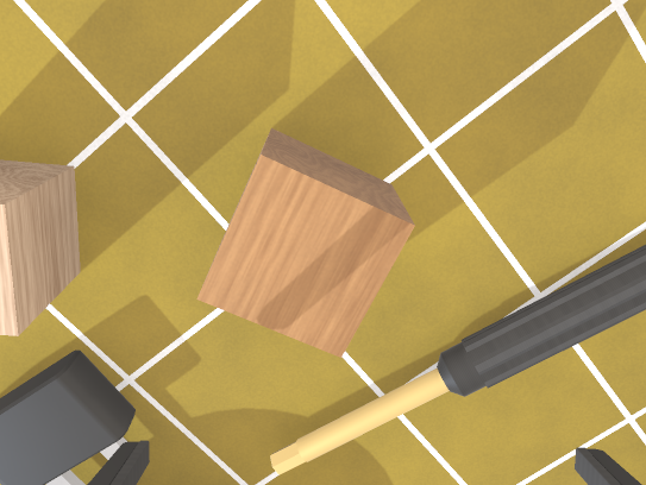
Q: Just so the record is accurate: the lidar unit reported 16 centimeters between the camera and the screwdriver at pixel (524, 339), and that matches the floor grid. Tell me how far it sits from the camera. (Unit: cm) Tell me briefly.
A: It's 16 centimeters away.
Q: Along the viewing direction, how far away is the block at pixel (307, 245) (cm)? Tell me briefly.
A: Depth: 12.5 centimeters.
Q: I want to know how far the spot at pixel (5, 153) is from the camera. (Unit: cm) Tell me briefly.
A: That's 15.3 centimeters.
